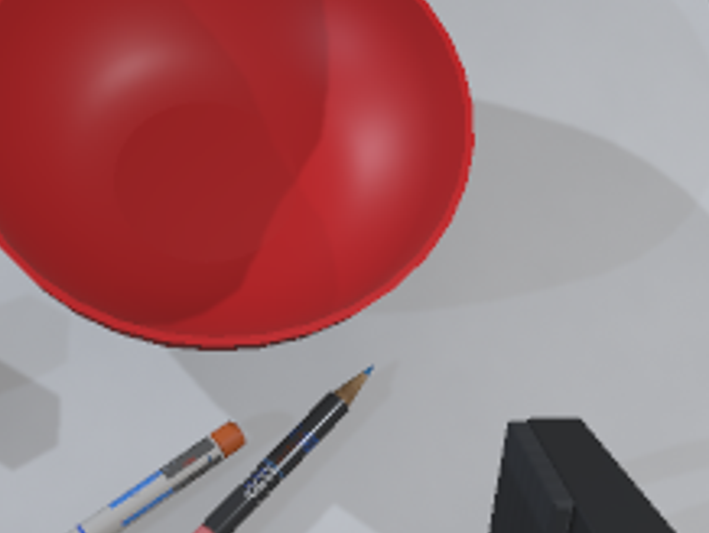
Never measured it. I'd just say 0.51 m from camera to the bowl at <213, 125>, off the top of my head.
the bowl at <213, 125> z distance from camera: 0.4 m
